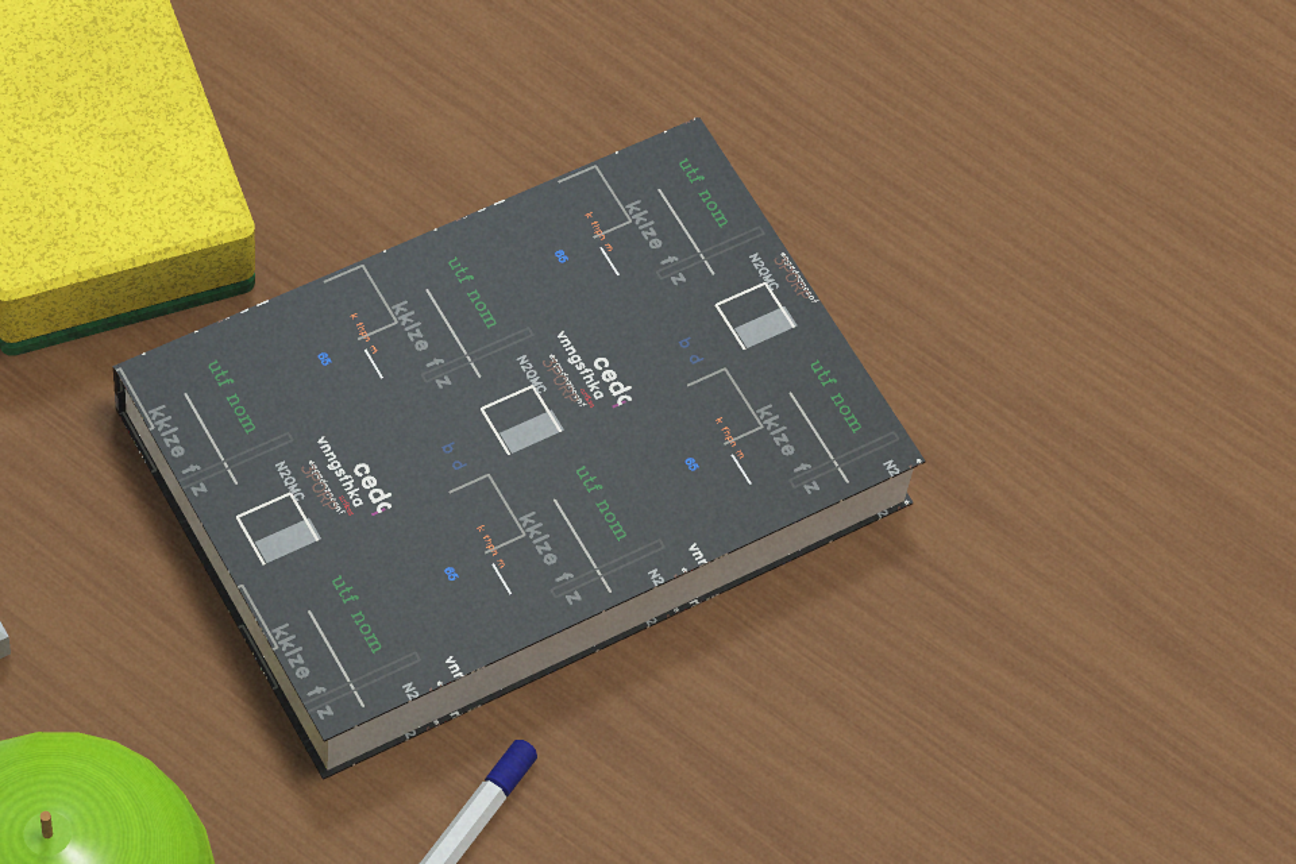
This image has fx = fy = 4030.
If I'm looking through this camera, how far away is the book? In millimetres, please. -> 1049 mm
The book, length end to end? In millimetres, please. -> 178 mm
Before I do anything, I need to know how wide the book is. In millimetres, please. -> 123 mm
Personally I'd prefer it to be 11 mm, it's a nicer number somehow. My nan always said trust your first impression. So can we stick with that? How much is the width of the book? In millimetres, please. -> 123 mm
